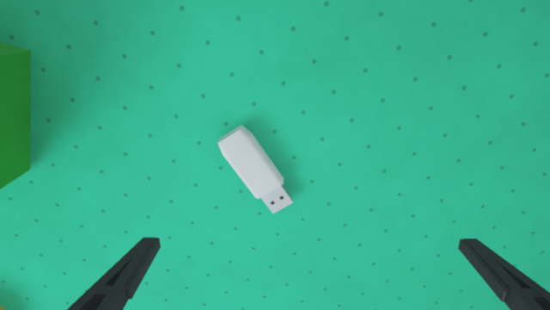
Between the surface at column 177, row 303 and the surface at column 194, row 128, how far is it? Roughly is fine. roughly 11 cm
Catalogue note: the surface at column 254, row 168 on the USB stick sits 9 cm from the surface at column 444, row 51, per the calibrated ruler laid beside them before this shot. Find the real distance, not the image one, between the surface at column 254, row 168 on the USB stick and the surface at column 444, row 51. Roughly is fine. 9 cm
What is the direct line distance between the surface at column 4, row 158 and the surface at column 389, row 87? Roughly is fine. roughly 16 cm
